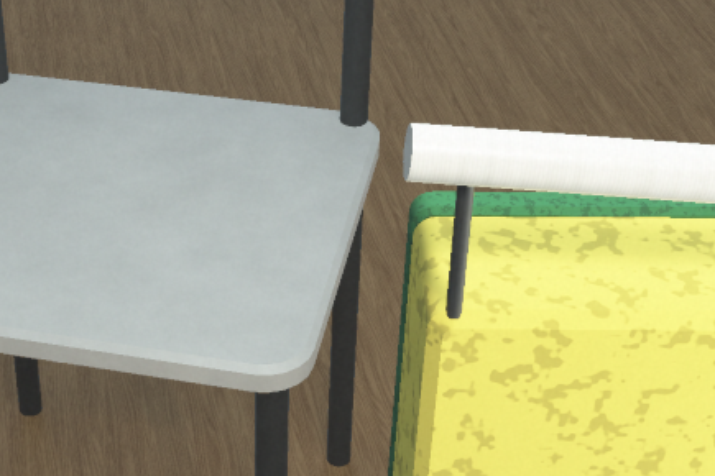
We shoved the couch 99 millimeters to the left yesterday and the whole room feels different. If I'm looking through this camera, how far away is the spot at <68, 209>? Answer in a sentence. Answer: I'd say 1420 millimeters.
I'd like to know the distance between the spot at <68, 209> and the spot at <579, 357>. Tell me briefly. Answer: About 1231 millimeters, straight-line.
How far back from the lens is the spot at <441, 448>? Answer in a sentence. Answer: It's 235 millimeters away.
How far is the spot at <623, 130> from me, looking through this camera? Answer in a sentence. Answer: It's 2467 millimeters away.
